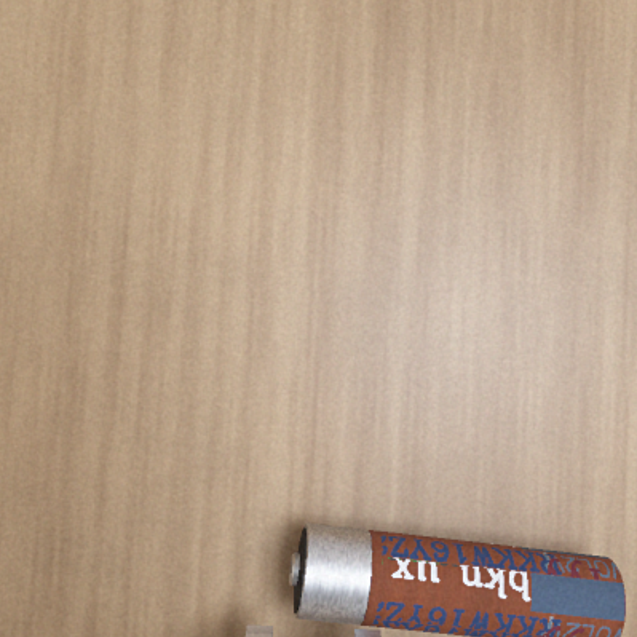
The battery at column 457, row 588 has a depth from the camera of 122 mm.
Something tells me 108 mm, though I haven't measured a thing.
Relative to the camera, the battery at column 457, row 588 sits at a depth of 122 mm.
